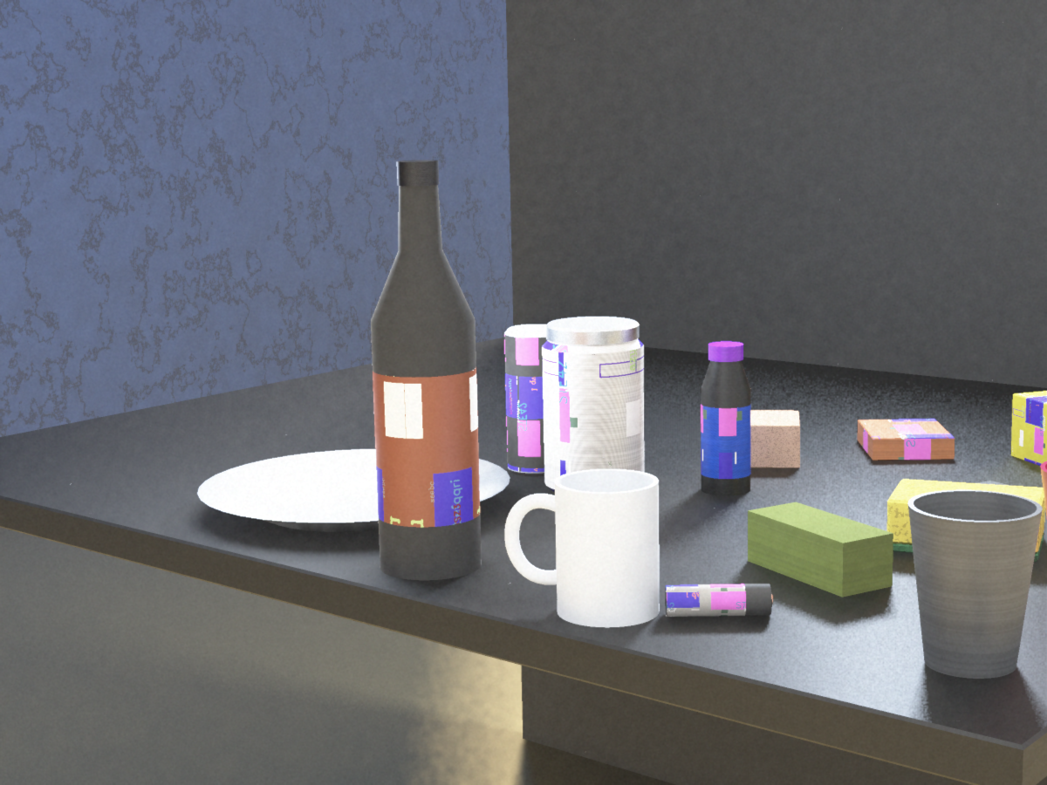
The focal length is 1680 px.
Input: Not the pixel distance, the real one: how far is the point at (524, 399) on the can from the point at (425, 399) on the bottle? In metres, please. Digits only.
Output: 0.33
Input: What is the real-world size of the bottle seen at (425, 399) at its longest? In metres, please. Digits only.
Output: 0.3
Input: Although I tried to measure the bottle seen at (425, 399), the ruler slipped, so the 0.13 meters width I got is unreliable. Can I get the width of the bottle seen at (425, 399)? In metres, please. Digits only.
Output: 0.07
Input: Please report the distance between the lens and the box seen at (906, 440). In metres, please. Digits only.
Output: 1.57
